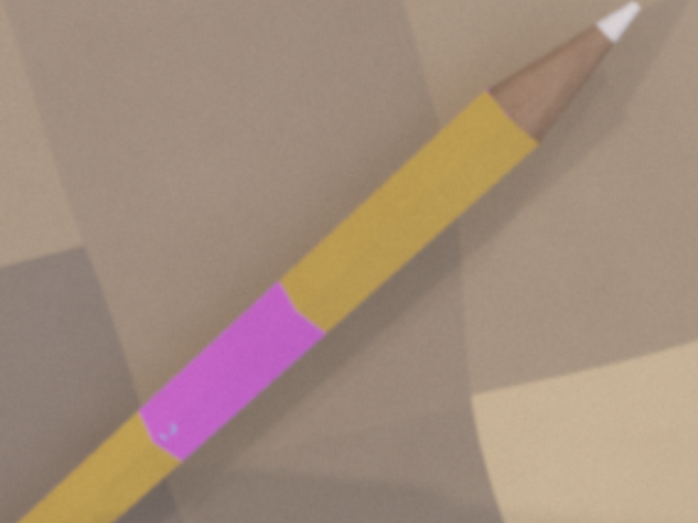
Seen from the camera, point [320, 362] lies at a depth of 0.15 metres.
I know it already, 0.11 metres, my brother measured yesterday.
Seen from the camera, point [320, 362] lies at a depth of 0.11 metres.
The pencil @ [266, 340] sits 0.1 metres from the camera.
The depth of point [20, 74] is 0.09 metres.
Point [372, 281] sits 0.1 metres from the camera.
